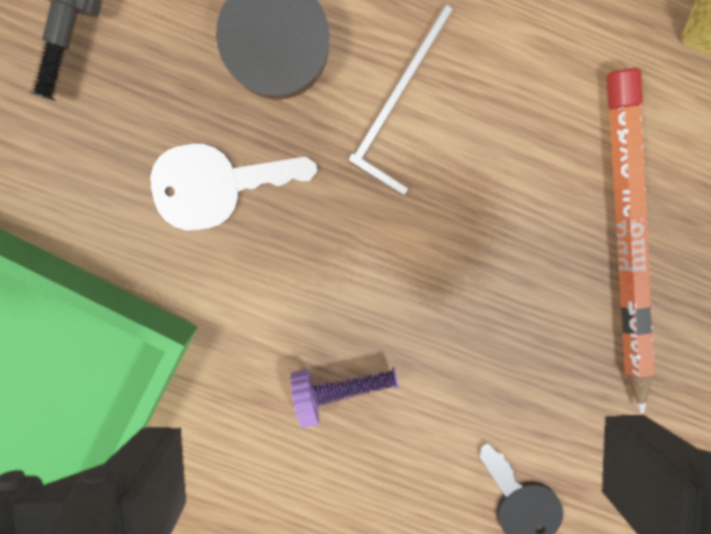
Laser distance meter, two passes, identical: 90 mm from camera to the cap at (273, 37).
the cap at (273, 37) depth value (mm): 90
